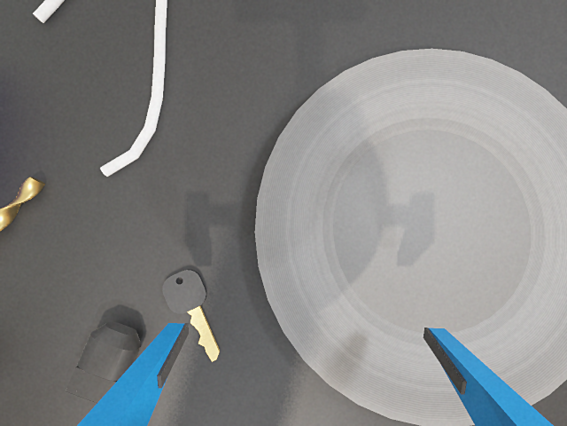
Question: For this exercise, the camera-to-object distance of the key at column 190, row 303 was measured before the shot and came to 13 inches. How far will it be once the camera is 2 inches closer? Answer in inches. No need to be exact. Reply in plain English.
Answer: It works out to 11 inches.

